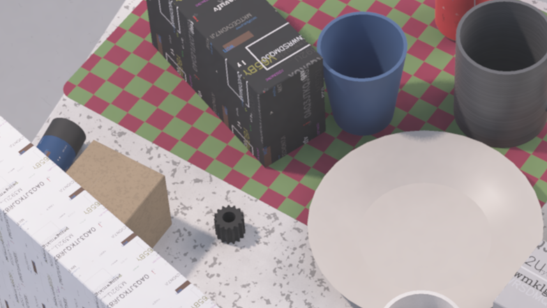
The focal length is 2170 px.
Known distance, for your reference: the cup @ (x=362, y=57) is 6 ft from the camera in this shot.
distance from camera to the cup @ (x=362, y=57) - 6 ft
